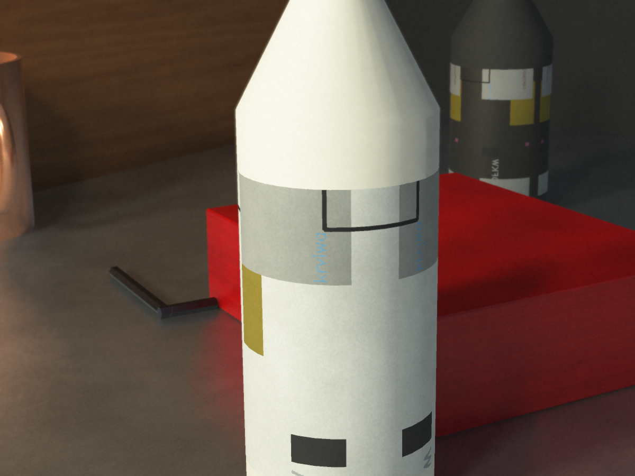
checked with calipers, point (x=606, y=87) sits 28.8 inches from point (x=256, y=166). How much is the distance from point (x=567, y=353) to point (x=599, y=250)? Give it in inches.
2.6
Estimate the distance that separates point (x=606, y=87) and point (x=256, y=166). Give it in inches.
28.8
